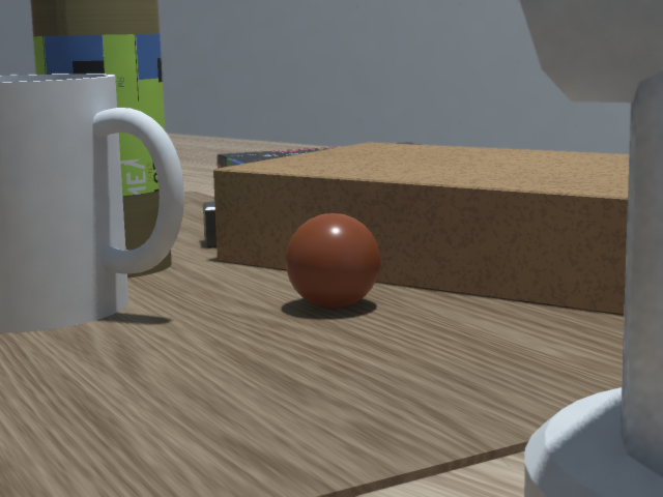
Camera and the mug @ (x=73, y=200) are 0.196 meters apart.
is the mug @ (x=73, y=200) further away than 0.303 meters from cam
No
